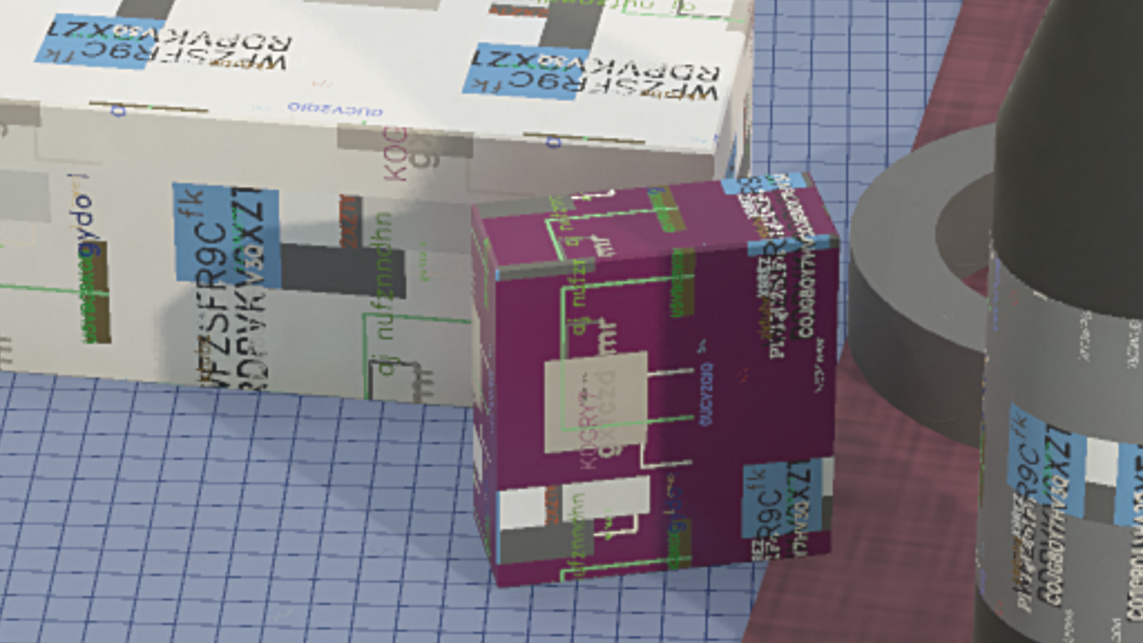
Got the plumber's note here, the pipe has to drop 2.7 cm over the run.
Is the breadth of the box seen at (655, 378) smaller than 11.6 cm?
yes
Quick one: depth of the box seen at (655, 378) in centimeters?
118.7 cm.
